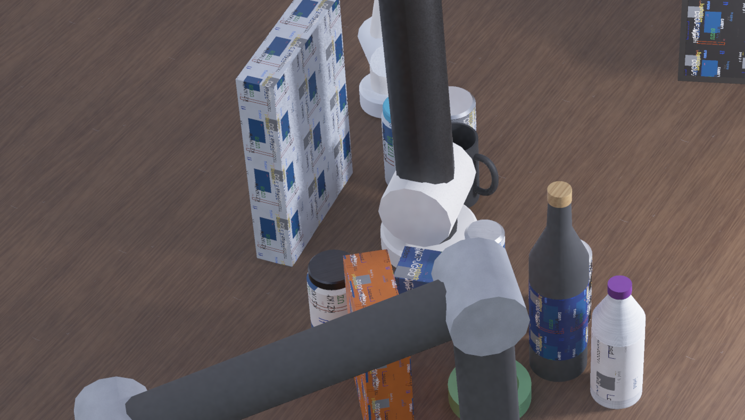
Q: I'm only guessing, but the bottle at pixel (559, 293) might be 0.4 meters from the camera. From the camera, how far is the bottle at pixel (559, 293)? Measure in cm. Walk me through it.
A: Real span: about 7.5 cm
Opposite edges: (529, 281), (588, 281)
Span in the image = 588 - 529 = 59 px
Focal length: about 2160 px
Distance from the camera = focal length * real span / span in the image = 2160 * 7.5 / 59 = 274.6 cm
